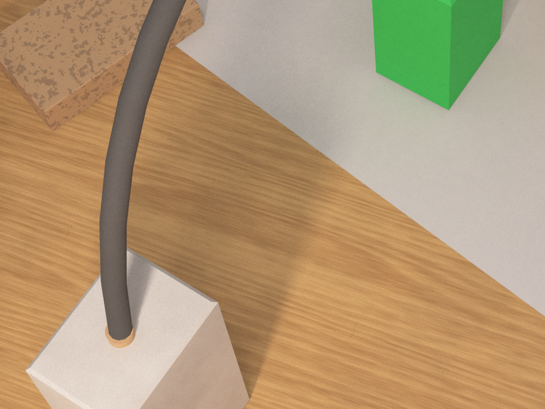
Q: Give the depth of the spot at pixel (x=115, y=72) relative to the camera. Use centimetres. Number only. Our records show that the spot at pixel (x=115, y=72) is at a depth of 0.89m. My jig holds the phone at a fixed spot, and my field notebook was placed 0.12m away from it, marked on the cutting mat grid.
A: 89
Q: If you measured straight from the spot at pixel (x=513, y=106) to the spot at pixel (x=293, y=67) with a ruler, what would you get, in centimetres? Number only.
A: 13.5
